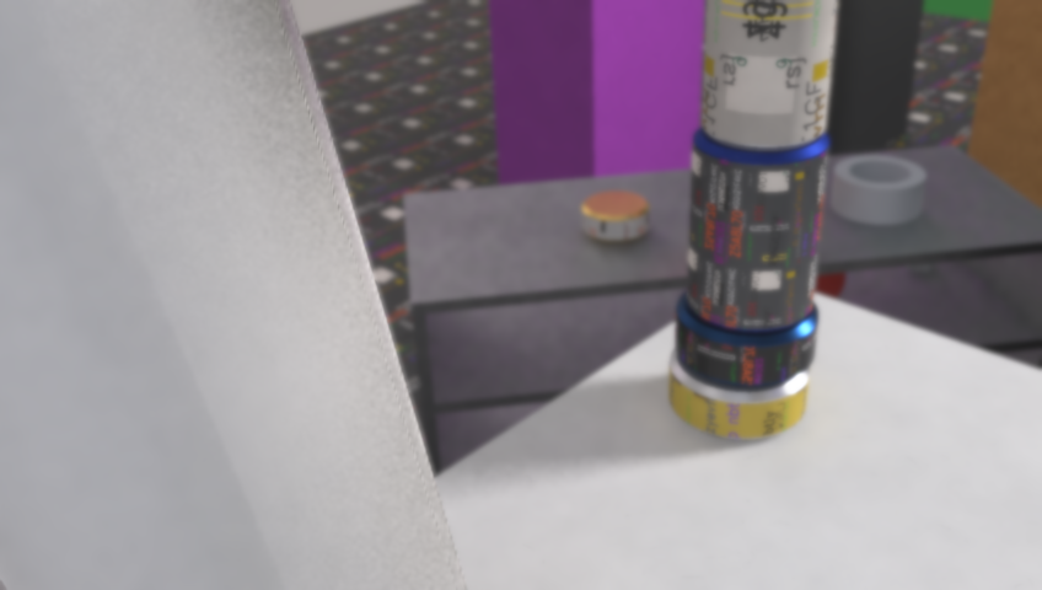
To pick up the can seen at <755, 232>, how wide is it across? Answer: 7.1 cm
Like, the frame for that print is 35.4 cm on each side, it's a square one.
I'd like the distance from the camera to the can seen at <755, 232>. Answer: 57.4 cm
